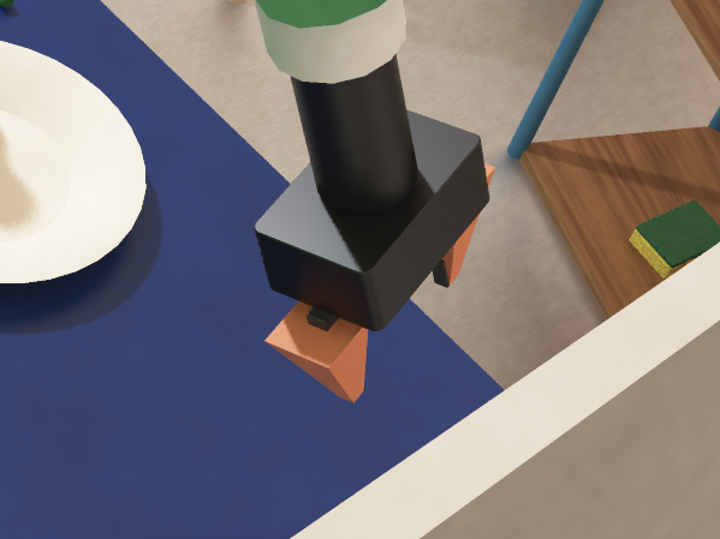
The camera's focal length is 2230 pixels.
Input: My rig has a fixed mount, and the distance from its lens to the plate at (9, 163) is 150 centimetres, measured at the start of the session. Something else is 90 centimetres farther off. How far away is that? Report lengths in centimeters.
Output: 240
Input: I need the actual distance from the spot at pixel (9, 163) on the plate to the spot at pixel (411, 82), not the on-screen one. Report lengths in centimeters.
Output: 173.3
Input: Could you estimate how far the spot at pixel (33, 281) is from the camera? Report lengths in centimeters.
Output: 141.8
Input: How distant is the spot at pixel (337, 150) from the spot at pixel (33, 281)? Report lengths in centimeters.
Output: 33.2
